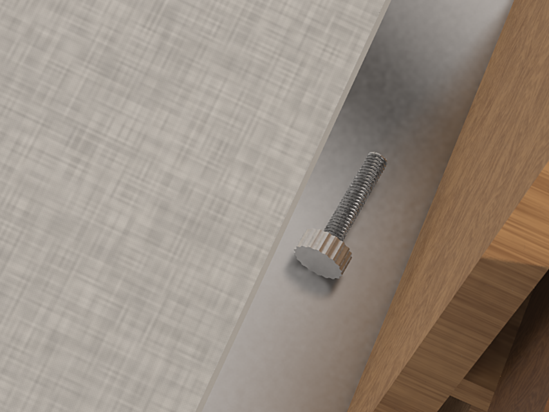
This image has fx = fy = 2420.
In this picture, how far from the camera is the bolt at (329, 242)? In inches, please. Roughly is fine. Roughly 33 inches.
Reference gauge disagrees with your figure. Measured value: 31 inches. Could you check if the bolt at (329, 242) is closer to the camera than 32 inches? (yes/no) Yes.
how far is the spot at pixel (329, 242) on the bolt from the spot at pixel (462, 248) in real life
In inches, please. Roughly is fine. Roughly 6 inches.
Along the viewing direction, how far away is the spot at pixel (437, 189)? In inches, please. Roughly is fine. Roughly 32 inches.
